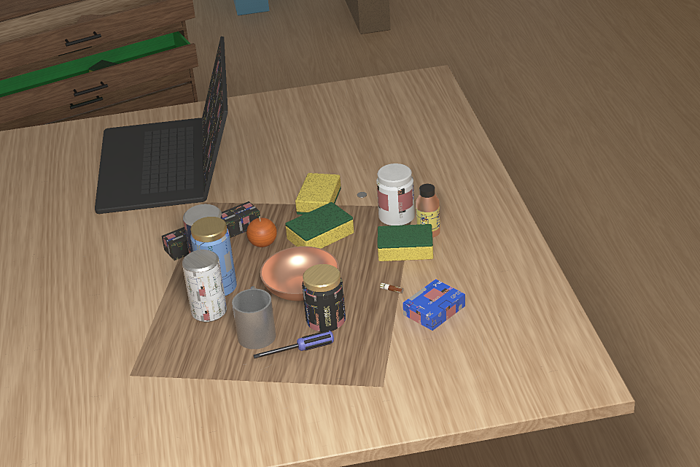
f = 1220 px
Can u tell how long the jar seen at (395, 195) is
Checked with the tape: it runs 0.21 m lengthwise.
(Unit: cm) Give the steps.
True span ≈ 21.0 cm (your figure)
There's nothing to calculate: the length is 21.0 cm.
